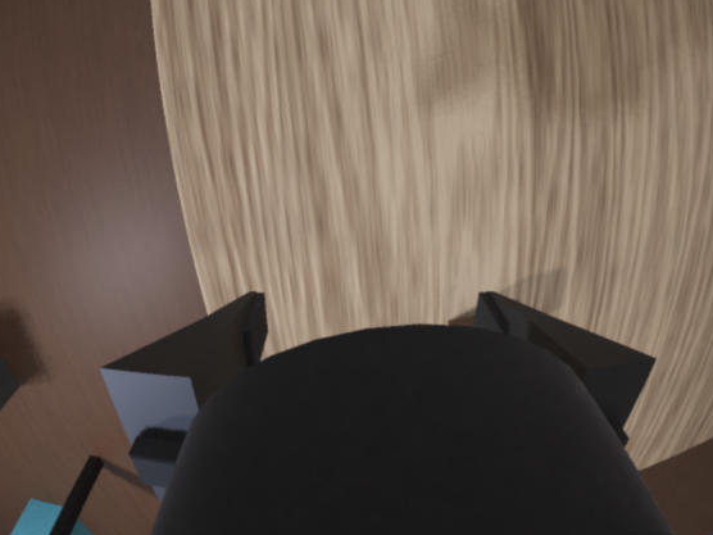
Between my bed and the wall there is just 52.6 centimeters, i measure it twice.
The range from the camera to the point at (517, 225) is 25.6 centimeters.
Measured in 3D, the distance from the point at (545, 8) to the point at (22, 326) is 191.7 centimeters.
